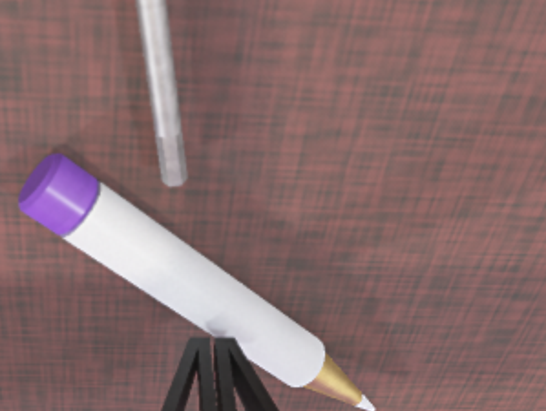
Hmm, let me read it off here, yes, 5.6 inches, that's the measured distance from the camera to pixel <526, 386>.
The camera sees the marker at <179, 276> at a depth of 3.8 inches.
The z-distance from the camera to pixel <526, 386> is 5.6 inches.
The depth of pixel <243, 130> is 3.7 inches.
